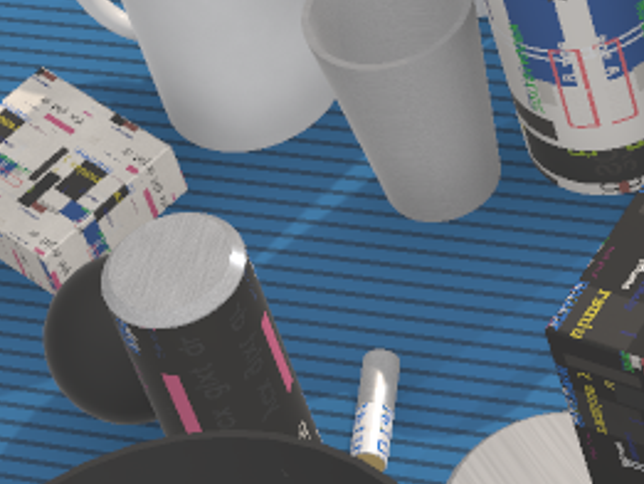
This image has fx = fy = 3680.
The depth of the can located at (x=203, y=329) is 1.3 meters.
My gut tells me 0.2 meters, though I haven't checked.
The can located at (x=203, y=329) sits 1.3 meters from the camera.
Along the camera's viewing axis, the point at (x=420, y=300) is 1.4 meters out.
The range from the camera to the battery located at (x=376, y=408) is 1.4 meters.
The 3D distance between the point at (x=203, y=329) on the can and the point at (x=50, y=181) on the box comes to 0.2 meters.
